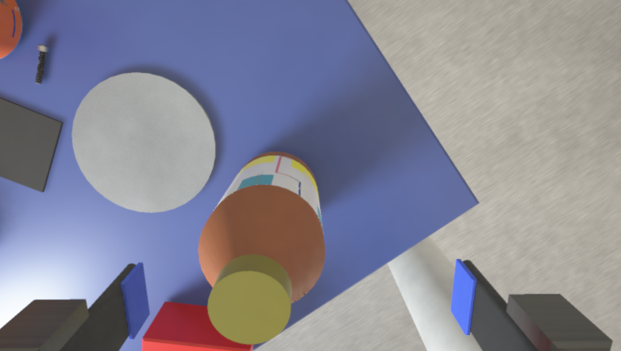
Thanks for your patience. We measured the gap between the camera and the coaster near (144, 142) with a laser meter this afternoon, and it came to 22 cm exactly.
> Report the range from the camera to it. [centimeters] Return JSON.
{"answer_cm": 22}
